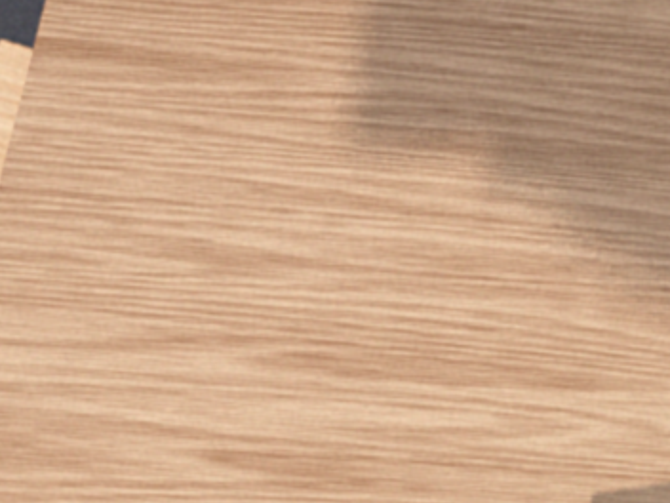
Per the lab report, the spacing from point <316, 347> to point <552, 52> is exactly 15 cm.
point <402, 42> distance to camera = 52.6 cm
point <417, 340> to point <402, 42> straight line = 12.4 cm
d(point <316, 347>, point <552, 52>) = 15 cm
